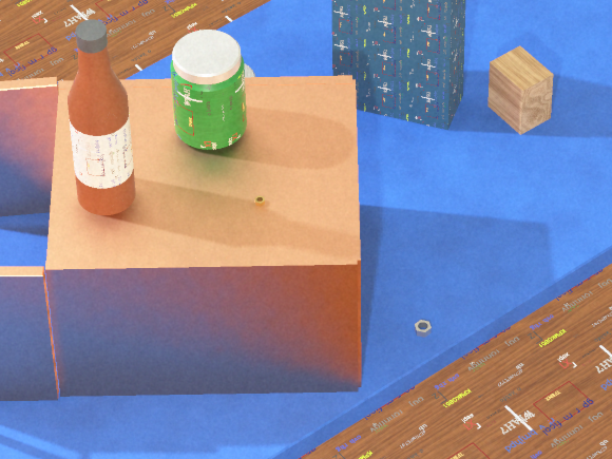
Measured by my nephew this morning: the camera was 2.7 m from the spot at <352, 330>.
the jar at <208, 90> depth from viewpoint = 2.67 m
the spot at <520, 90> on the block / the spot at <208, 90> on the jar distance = 0.41 m
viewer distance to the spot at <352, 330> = 2.7 m
